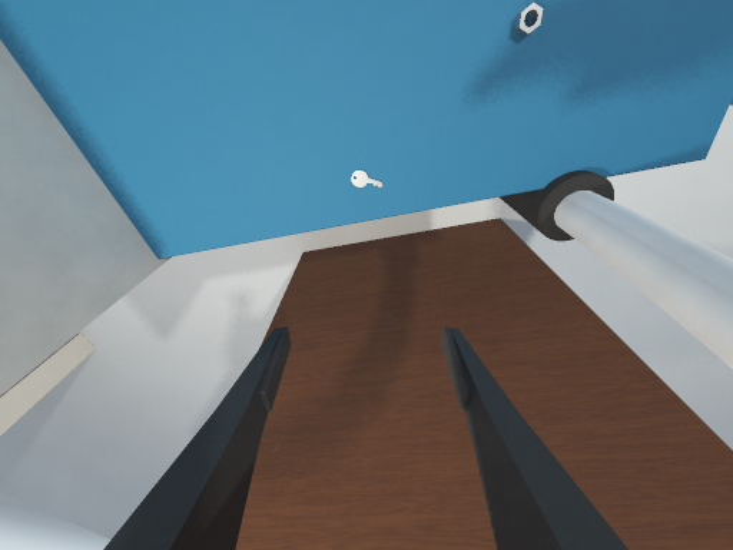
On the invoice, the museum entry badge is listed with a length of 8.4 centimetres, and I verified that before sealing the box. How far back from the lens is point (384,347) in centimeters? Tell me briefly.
Approximately 62.8 centimeters.
